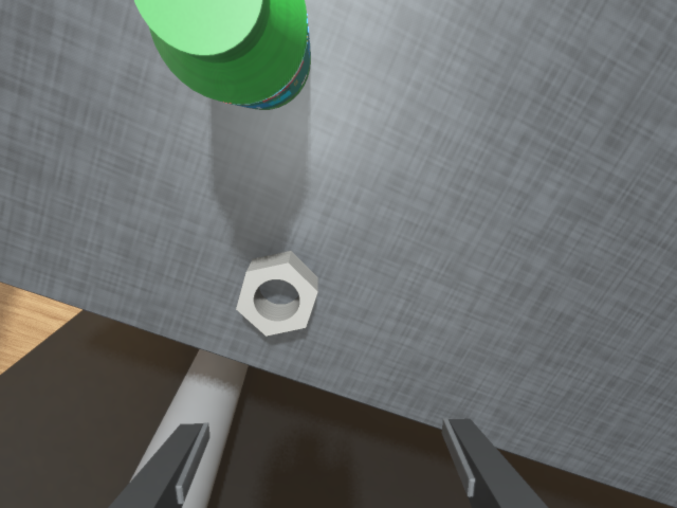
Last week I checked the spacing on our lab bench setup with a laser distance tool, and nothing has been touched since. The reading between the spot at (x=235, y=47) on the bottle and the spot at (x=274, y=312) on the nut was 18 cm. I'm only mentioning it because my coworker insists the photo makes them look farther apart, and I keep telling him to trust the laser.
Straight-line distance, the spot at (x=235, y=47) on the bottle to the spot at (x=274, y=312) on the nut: 18 cm.
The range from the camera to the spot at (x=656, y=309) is 29.1 cm.
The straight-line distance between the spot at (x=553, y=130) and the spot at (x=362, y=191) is 12.7 cm.
